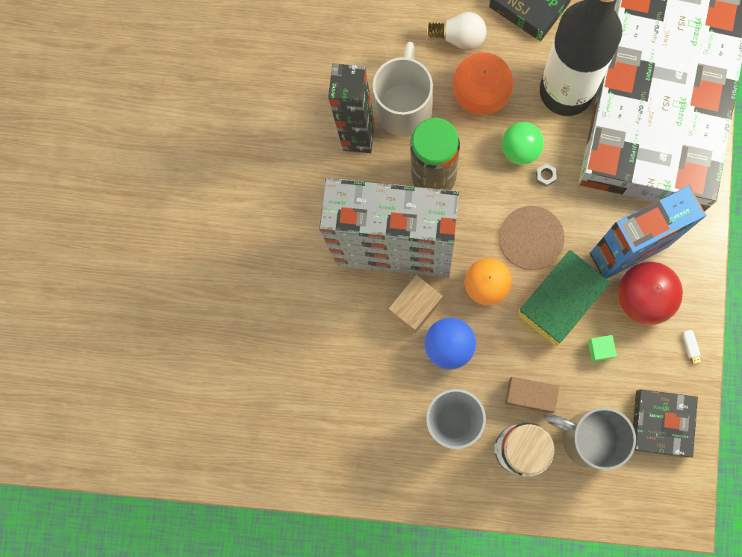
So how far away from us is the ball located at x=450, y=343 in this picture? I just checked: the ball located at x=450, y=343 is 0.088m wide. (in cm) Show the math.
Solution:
Physical size ≈ 8.8 cm, as given
Endpoints: (425, 343), (475, 343)
Apparent size = 475 − 425 = 50 px
Focal length ≈ 920 px
Distance from the camera = focal length × physical size / apparent size = 920 × 8.8 / 50 = 161.9 cm
